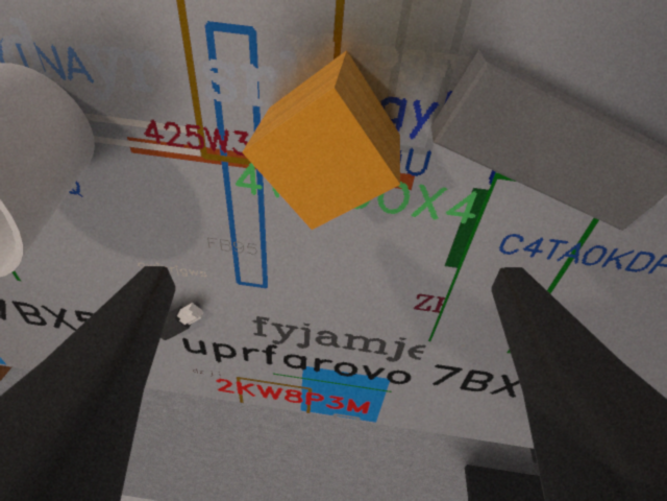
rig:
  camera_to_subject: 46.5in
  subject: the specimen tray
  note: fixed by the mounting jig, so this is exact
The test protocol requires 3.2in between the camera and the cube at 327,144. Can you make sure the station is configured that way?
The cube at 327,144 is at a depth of 6in.
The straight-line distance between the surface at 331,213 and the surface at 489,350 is 7.5in.
